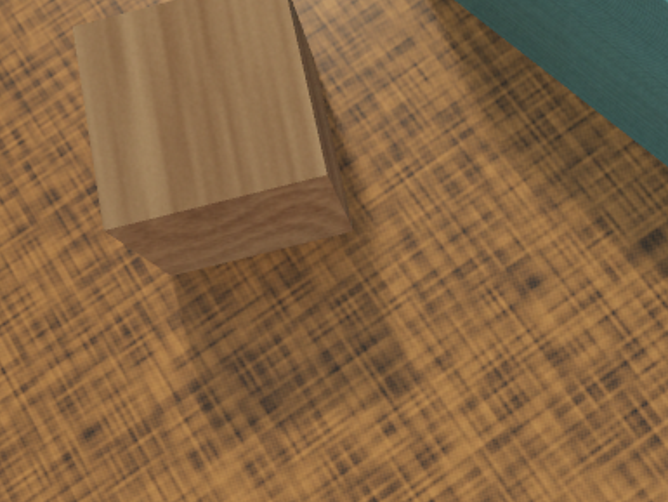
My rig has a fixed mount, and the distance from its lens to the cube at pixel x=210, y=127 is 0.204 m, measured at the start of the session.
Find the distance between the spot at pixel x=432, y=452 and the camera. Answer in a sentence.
Along the camera's viewing axis, the spot at pixel x=432, y=452 is 0.23 m out.

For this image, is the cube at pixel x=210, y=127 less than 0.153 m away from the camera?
no

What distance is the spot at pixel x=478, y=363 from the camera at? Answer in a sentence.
The z-distance from the camera to the spot at pixel x=478, y=363 is 0.233 m.

